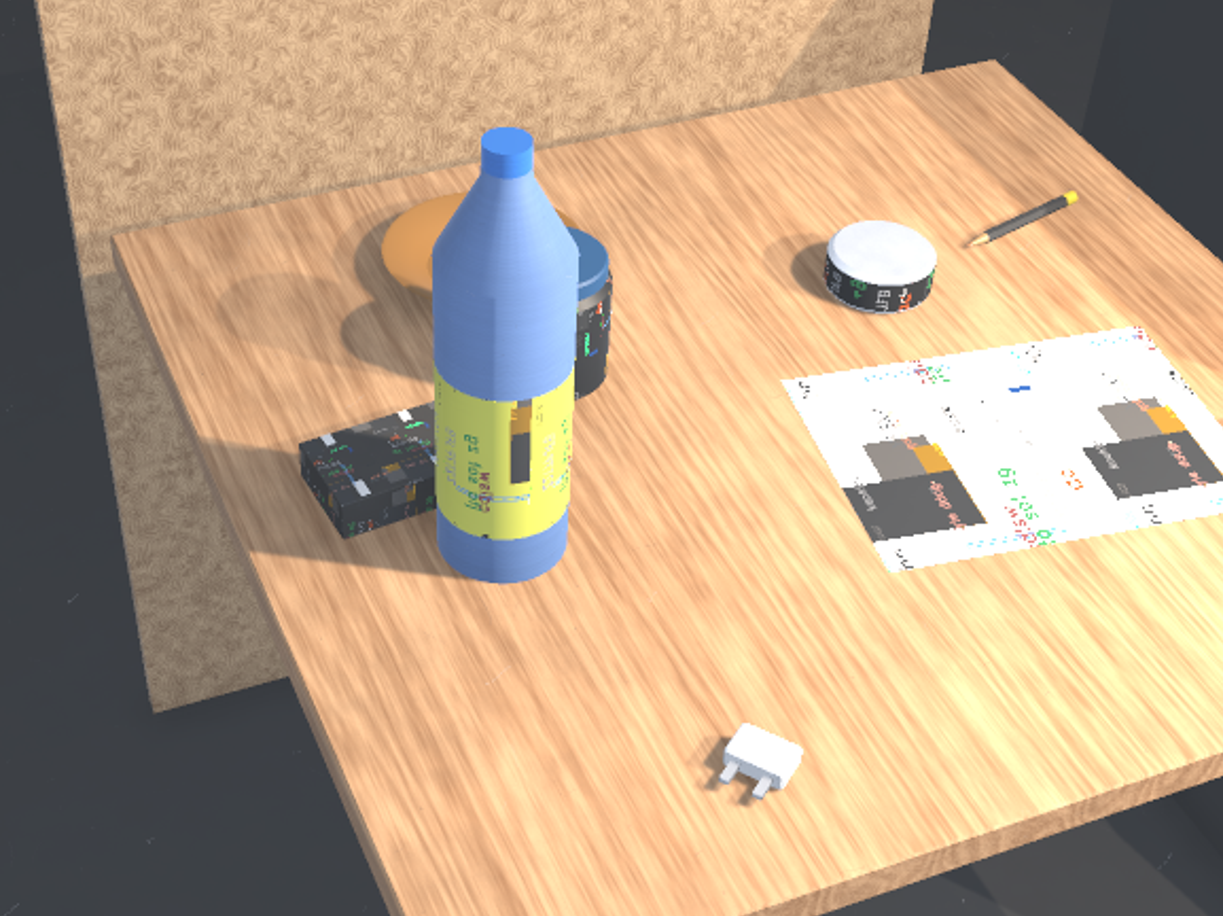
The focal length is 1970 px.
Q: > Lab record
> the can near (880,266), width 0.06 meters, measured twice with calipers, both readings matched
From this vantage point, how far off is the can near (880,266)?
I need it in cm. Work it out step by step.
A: Real size = 6.0 cm (your figure)
Edges: (825, 267), (933, 267)
Size in pixels = 933 - 825 = 108 px
Distance from the camera = focal length * real size / size in pixels = 1970 * 6.0 / 108 = 109.4 cm
